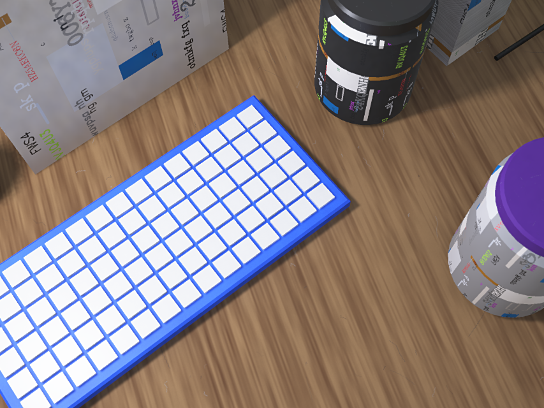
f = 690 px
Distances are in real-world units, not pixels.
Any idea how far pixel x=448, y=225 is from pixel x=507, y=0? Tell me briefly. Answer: roughly 20.8 cm
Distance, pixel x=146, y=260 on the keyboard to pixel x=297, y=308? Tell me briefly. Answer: About 12.4 cm.
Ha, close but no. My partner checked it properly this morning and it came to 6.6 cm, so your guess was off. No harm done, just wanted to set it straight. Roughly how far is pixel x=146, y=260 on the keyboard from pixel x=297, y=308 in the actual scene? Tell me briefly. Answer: 6.6 cm
